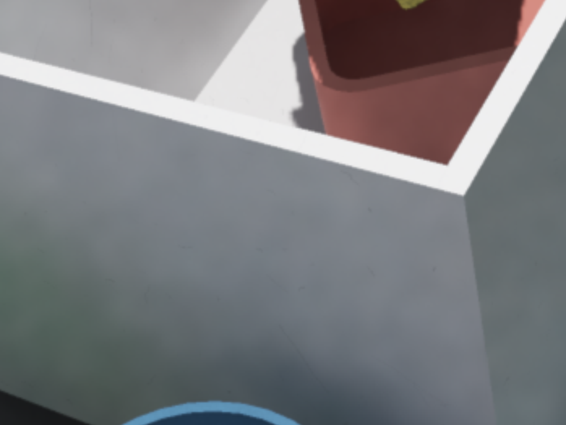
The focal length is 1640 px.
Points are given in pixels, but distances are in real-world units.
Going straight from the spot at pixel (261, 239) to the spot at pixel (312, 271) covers 0.6 inches.
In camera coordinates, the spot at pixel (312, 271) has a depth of 16.1 inches.
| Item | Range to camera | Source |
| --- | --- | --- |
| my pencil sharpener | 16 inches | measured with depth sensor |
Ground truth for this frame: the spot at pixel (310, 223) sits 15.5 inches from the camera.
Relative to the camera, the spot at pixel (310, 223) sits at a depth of 15.5 inches.
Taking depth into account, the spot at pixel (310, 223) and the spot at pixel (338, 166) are 1 inch apart.
